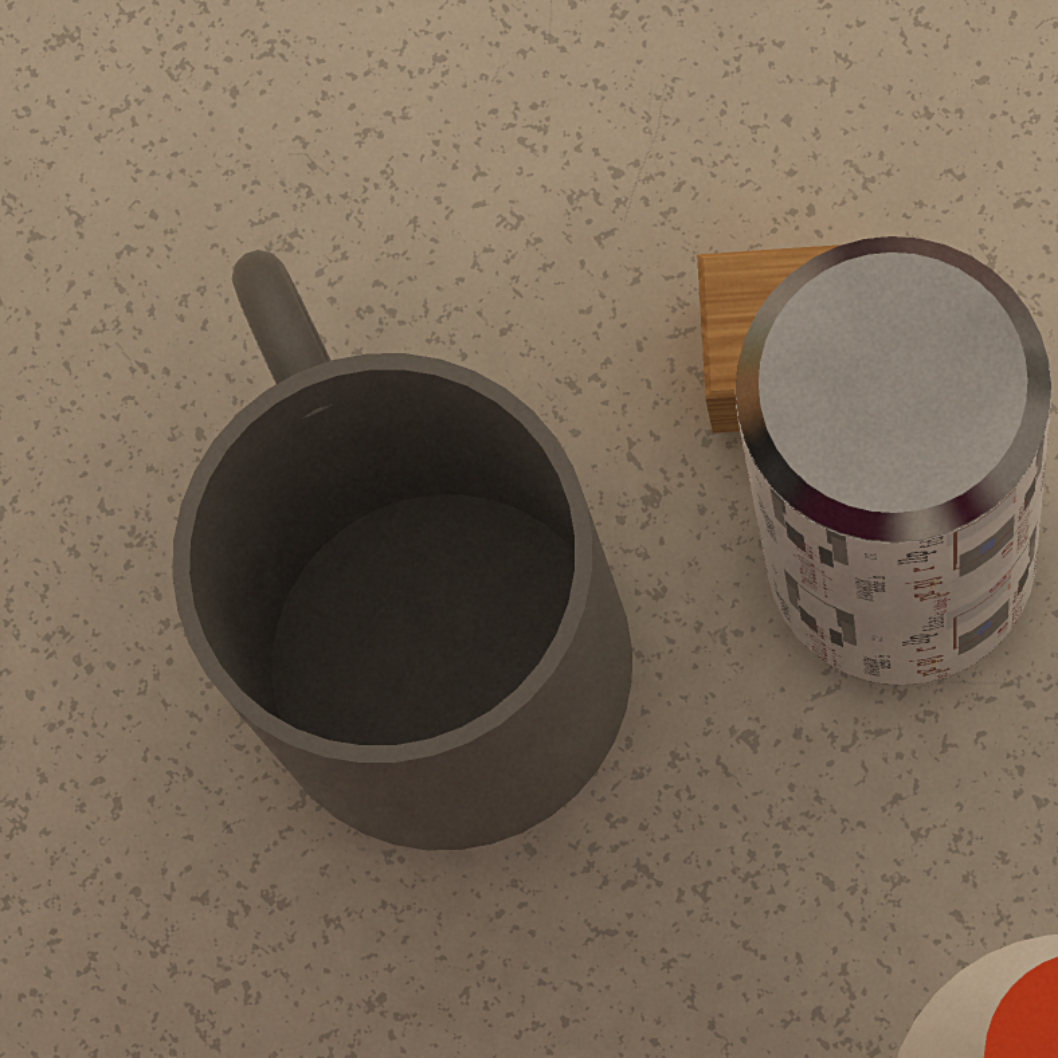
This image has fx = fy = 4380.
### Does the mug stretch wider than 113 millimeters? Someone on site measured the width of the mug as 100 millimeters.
no

